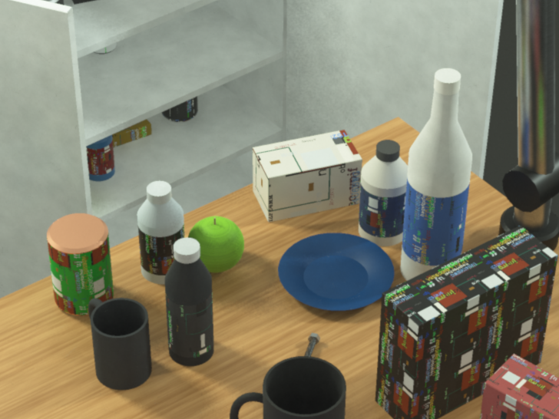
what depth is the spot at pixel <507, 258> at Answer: 1.73 metres.
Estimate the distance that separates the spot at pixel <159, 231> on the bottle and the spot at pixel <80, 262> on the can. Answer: 0.11 metres.
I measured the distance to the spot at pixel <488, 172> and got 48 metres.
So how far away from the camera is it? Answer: It looks closer to 3.22 metres, so I'd double-check that 48 metres.
